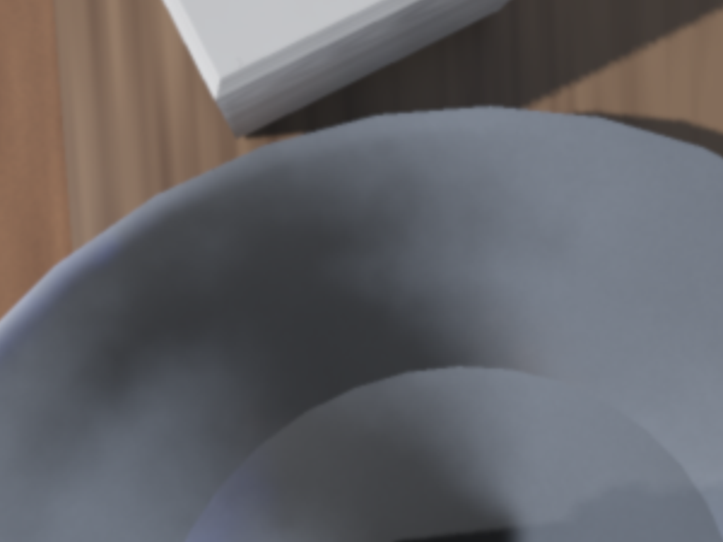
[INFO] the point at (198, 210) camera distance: 89 millimeters
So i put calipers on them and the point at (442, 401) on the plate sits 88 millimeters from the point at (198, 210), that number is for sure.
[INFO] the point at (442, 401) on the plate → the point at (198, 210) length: 88 millimeters
